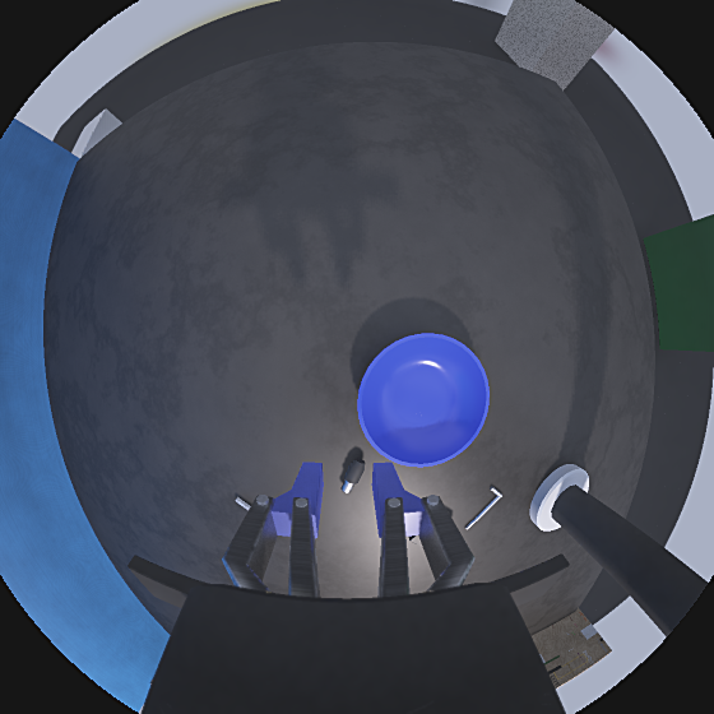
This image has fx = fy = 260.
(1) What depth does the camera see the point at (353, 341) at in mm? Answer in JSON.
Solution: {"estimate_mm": 220}
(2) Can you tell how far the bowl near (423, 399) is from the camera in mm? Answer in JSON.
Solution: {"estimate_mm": 218}
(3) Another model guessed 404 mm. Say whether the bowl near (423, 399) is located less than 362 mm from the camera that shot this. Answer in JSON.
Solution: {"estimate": true}
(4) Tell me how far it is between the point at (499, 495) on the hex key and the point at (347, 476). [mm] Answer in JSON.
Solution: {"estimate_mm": 166}
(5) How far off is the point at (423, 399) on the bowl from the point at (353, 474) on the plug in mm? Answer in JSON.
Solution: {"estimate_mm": 90}
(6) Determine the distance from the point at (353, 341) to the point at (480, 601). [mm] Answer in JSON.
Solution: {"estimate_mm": 201}
